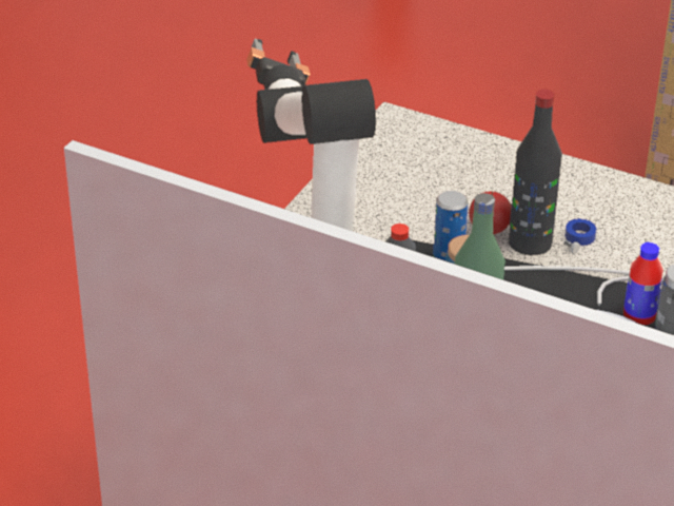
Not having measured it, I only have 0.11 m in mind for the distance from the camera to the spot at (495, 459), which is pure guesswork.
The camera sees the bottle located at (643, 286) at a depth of 2.71 m.
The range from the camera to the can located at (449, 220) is 2.8 m.
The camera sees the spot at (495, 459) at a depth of 2.24 m.
